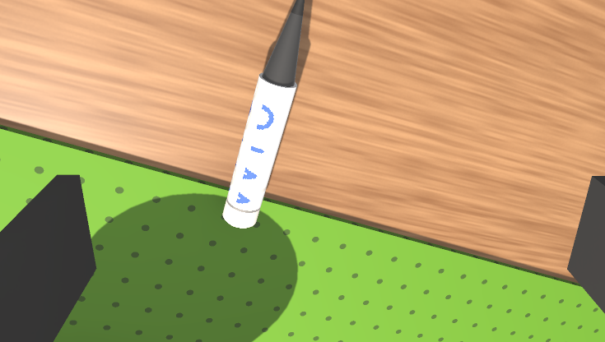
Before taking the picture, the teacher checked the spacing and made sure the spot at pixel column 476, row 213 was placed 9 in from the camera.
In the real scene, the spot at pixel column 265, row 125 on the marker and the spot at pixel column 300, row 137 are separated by 1 in, point to point.
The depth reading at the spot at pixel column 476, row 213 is 9 in.
